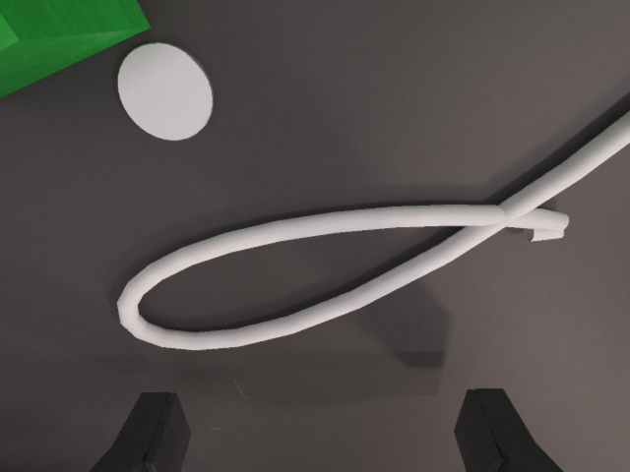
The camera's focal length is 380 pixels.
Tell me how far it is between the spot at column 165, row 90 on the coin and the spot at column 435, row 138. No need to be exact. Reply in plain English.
I'd say 6 cm.

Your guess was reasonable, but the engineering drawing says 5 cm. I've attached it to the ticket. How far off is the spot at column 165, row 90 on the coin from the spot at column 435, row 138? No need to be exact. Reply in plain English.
I get 5 cm.

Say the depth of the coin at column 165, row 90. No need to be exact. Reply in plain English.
7 cm.

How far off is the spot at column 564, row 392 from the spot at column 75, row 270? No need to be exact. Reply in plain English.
14 cm

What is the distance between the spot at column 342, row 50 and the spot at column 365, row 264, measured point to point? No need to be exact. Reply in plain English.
I get 5 cm.

